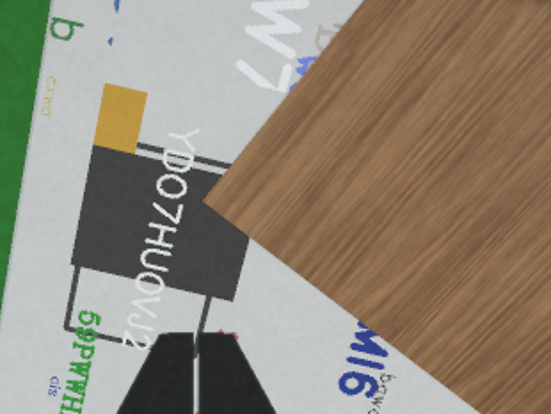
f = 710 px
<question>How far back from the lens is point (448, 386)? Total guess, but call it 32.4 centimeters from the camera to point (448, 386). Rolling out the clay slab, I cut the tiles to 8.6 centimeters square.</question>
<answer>38 centimeters</answer>
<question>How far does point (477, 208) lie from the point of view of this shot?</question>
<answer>35.7 centimeters</answer>
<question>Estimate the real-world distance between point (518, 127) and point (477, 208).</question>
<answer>4.2 centimeters</answer>
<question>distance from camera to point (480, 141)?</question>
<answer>34.9 centimeters</answer>
